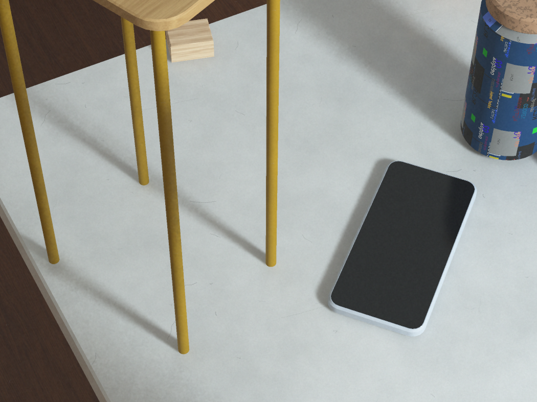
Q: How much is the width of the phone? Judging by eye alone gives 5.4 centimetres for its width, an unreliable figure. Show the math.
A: Depth ≈ 95.6 cm
Opposite edges: (358, 229), (449, 264)
Size in the image = sqrt((449 - 358)^2 + (264 - 229)^2) = 97 px
Focal length ≈ 1310 px
Actual size = depth * size in the image / focal length = 95.6 * 97 / 1310 = 7.1 cm
